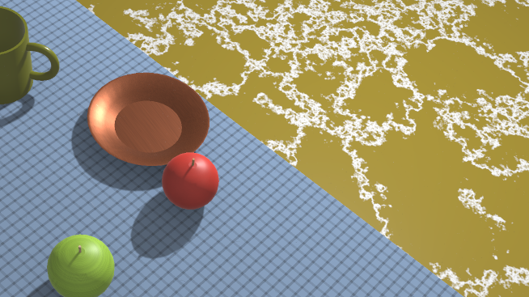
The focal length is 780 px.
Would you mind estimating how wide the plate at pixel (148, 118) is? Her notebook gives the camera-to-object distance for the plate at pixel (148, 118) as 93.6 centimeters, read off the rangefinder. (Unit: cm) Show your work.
Distance from the camera = 93.6 cm (from the question)
Edge pixels: (87, 119), (209, 119)
Size in the image = 209 - 87 = 122 px
Real size = distance from the camera * size in the image / focal length = 93.6 * 122 / 780 = 14.6 cm
